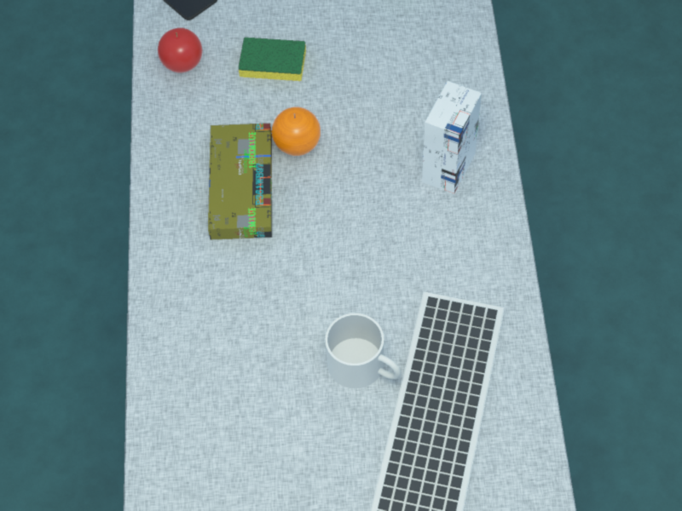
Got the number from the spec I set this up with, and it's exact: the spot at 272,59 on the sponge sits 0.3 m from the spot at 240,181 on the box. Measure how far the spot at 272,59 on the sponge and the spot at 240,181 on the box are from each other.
No need to estimate: it's 0.3 m.
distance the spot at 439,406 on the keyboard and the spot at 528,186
1.44 m
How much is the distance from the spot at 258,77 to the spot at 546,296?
I get 1.13 m.
